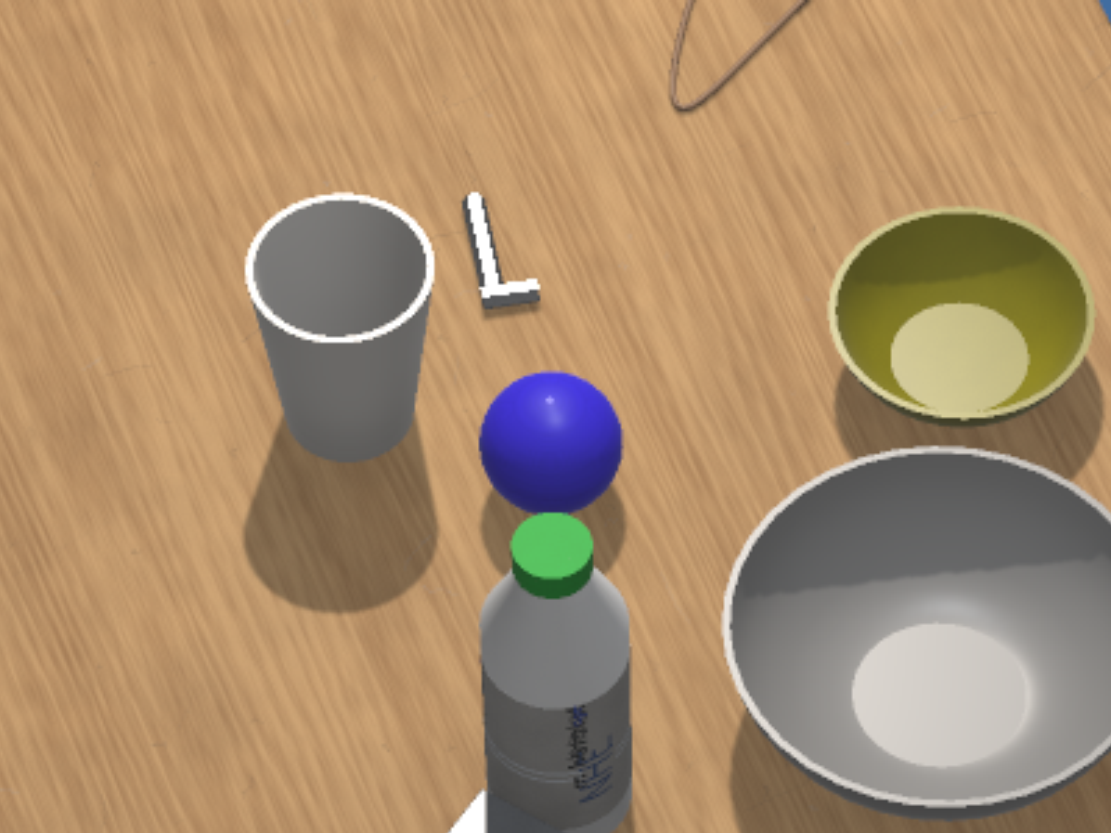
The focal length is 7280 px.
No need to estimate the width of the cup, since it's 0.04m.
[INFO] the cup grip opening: 0.04m
